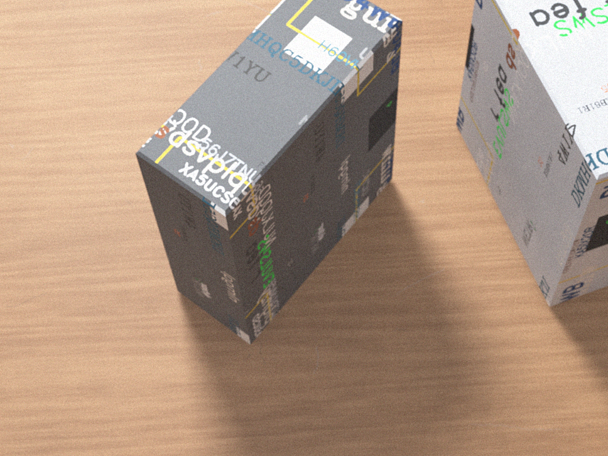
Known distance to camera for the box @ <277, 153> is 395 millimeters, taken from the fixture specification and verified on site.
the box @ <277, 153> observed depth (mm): 395
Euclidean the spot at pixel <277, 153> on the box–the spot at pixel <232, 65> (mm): 39
